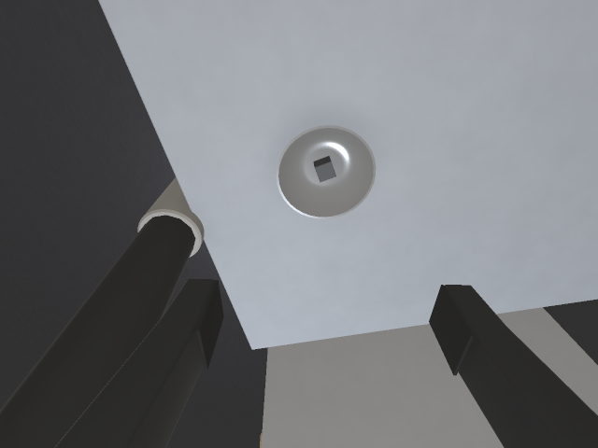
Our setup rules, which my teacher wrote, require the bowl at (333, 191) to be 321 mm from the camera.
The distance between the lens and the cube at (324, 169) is 378 mm.
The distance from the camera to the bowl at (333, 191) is 417 mm.
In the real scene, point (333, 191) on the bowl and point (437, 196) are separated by 155 mm, point to point.
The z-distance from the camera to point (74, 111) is 1185 mm.
